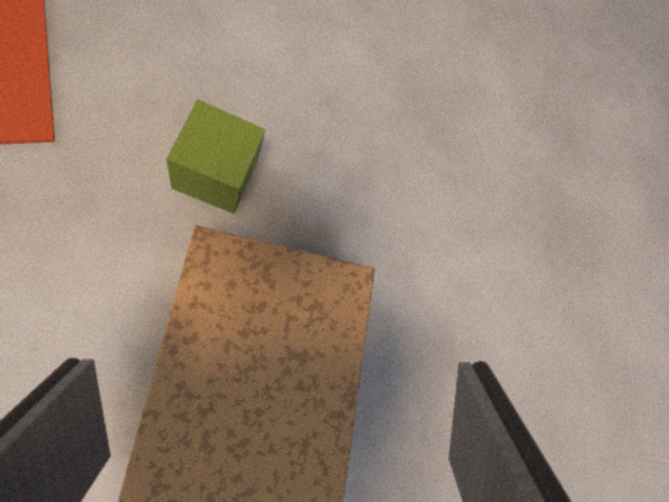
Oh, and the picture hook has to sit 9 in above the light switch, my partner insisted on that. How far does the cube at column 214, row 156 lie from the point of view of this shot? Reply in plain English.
About 7 in from the camera.
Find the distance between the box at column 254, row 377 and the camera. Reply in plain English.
Its depth is about 6 in.
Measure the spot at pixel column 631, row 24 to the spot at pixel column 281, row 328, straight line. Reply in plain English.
The distance is about 13 in.
